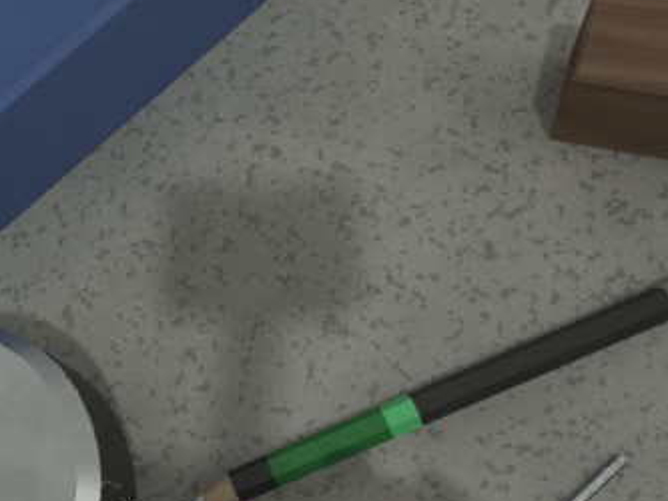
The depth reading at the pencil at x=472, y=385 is 18.6 cm.
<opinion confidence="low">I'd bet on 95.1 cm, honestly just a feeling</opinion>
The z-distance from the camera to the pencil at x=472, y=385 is 18.6 cm.
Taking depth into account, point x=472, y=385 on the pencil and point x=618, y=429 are 3.5 cm apart.
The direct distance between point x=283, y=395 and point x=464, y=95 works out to 9.8 cm.
